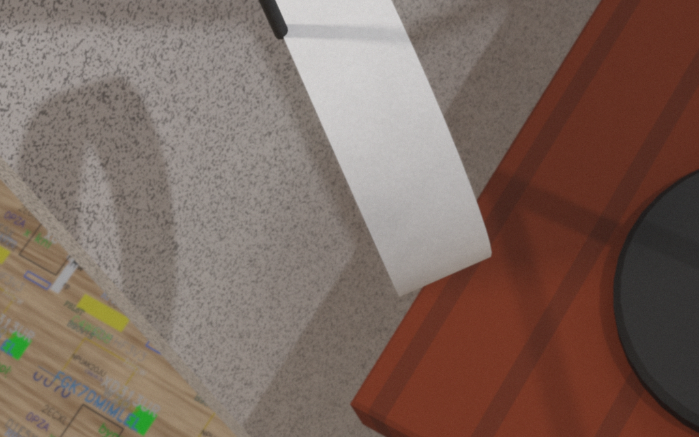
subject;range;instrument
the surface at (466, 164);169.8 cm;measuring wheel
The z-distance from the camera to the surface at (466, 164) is 169.8 cm.
